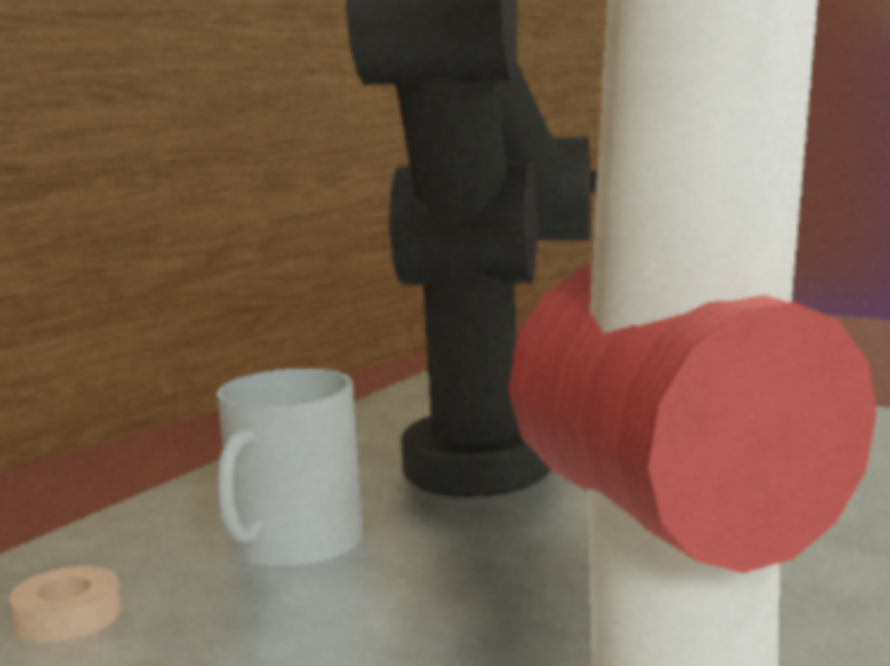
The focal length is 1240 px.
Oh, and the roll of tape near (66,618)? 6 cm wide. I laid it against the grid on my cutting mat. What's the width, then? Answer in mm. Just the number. 60
